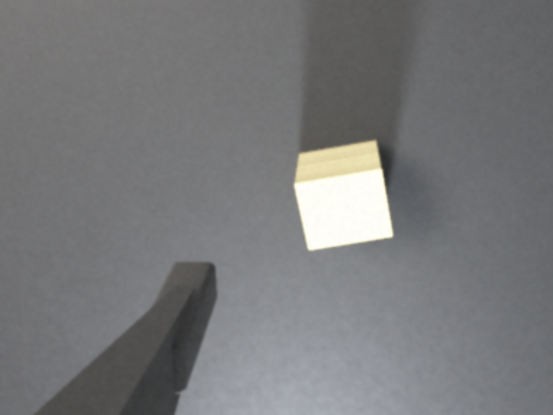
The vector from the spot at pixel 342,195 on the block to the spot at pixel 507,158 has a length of 96 mm.
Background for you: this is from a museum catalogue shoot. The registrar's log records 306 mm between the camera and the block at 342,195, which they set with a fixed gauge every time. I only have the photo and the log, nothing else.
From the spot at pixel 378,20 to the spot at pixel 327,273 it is 138 mm.
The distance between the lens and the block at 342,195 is 306 mm.
